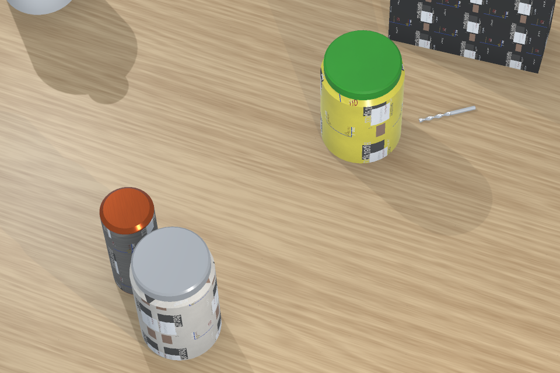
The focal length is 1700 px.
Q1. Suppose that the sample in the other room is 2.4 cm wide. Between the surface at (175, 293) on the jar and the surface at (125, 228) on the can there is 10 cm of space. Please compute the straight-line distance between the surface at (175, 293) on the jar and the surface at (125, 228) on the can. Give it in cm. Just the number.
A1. 10

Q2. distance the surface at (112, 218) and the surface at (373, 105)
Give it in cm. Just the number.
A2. 33

